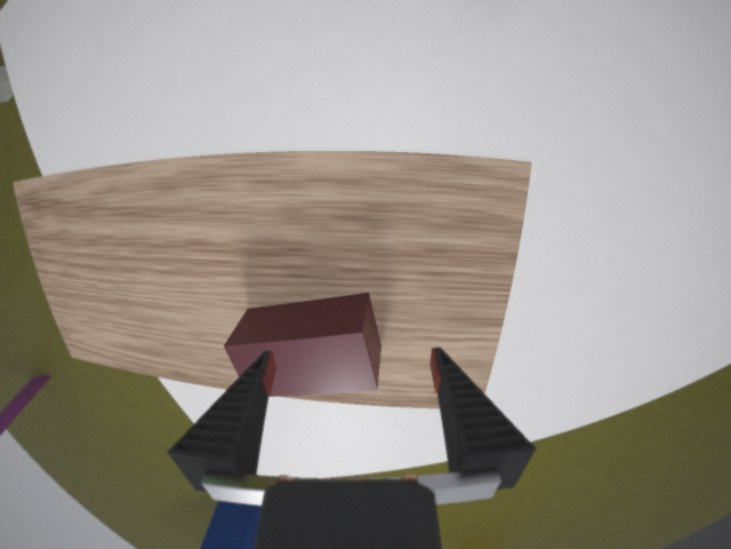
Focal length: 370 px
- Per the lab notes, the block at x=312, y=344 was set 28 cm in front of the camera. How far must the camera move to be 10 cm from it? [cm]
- 18 cm
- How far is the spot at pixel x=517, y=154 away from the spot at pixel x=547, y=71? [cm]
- 7 cm
